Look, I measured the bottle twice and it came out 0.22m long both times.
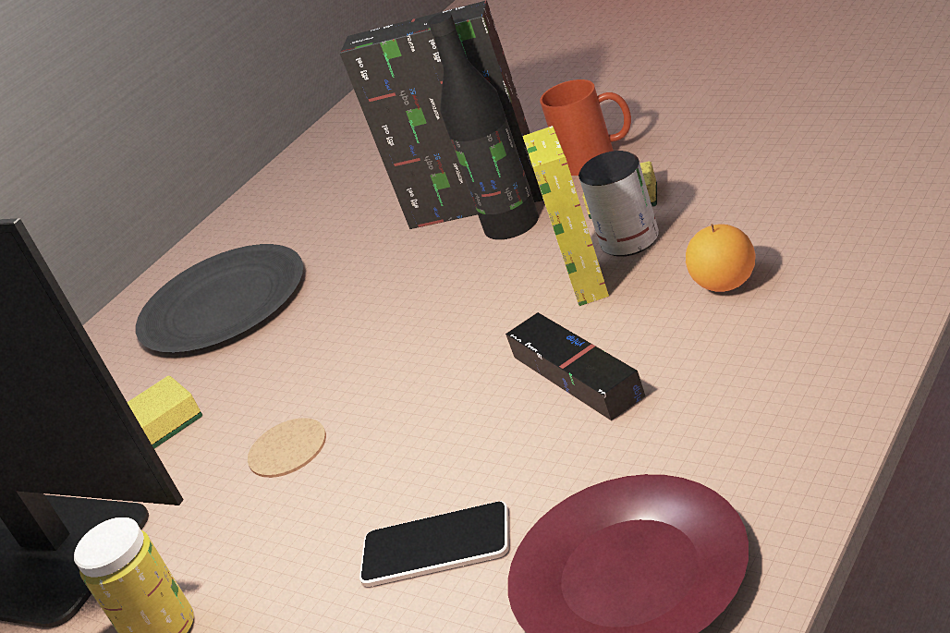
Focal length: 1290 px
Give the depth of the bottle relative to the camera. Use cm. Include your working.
True size ≈ 22.0 cm, as given
Endpoints: (439, 14), (514, 237)
Size in pixels = √((514 - 439)² + (237 - 14)²) = 235 px
Depth = focal length · true size / size in pixels = 1290 · 22.0 / 235 = 120.8 cm
